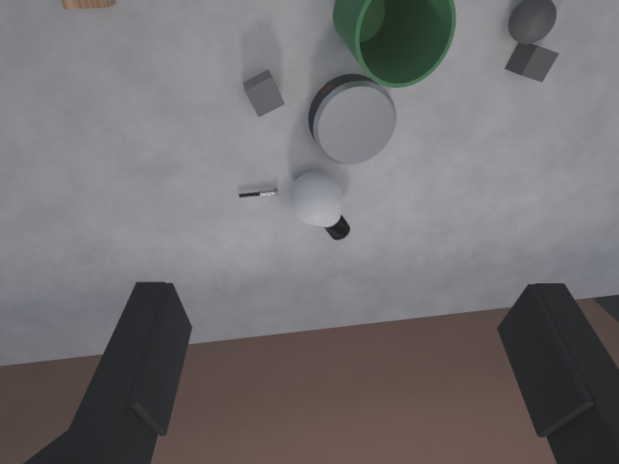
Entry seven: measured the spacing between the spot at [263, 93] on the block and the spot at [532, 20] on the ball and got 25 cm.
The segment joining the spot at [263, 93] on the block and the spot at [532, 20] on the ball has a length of 25 cm.
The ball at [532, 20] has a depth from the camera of 34 cm.
